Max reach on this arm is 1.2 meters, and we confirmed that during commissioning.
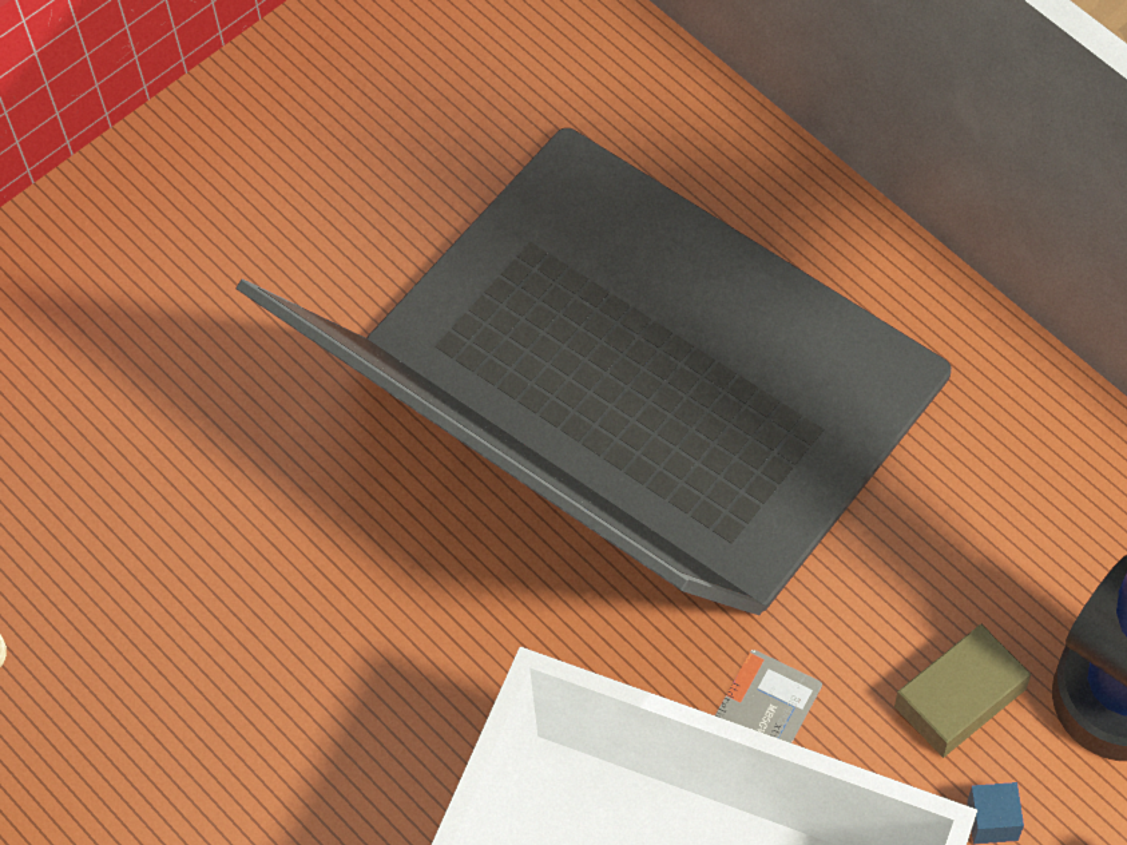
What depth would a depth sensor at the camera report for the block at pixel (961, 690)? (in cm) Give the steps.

Physical size ≈ 8.1 cm
Edge pixels: (916, 728), (1009, 651)
Apparent size = √((1009 - 916)² + (728 - 651)²) = 121 px
Focal length ≈ 2520 px
Depth = focal length · physical size / apparent size = 2520 · 8.1 / 121 = 168.7 cm
